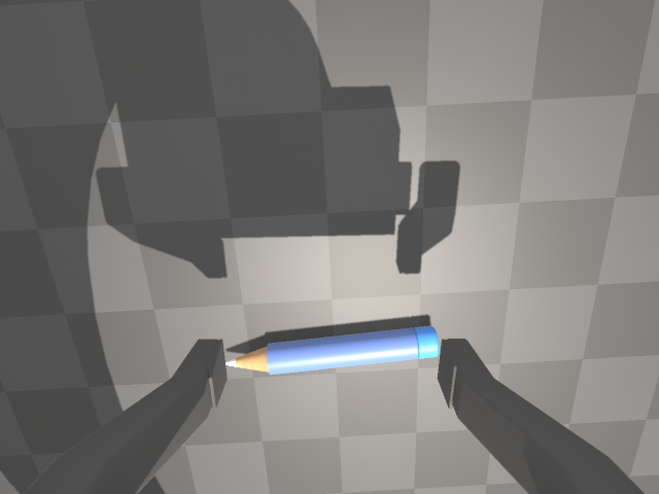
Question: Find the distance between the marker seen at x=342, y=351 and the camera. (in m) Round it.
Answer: around 0.2m

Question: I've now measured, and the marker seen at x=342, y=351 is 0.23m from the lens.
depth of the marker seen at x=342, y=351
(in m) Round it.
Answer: 0.23m

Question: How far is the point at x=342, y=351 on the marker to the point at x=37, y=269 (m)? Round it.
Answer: around 0.18m

